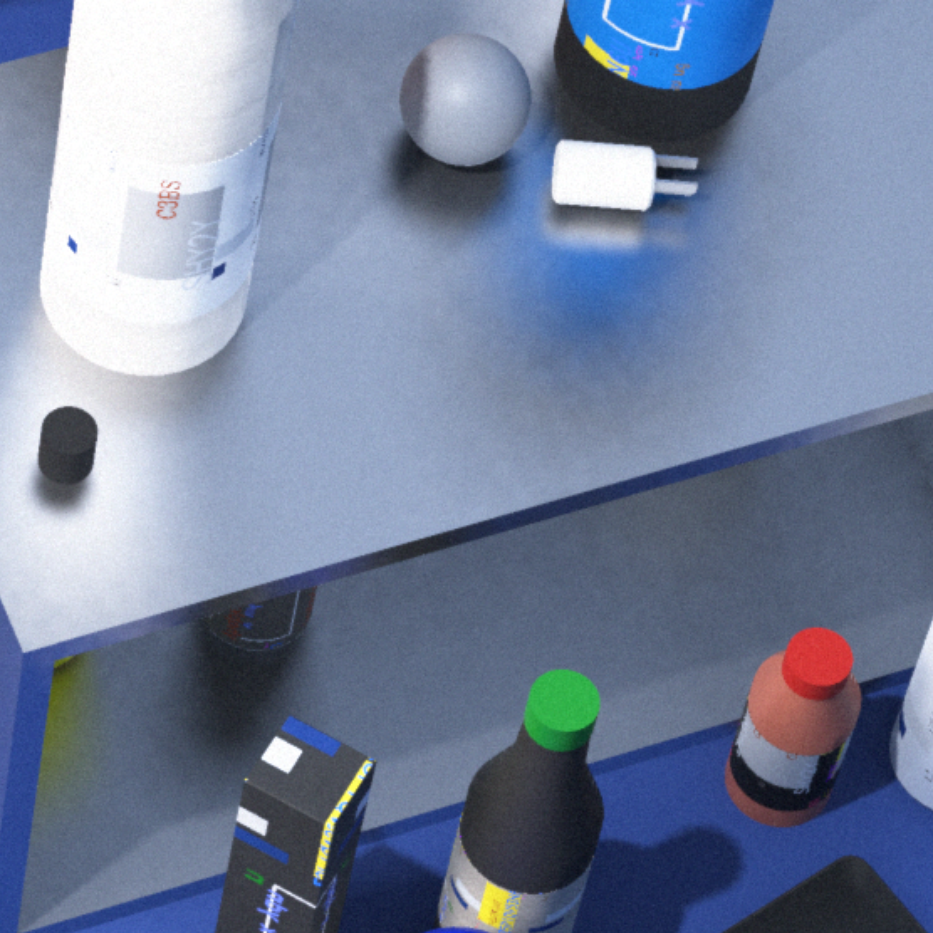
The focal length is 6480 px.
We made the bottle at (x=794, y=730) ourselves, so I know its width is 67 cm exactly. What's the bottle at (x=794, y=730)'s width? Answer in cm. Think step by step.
67 cm can't be right, so I'll go by the picture.
Distance ≈ 290.2 cm
Edges: (743, 709), (848, 744)
Size in pixels = sqrt((848 - 743)^2 + (744 - 709)^2) = 111 px
True size = distance * size in pixels / focal length = 290.2 * 111 / 6480 = 5.0 cm
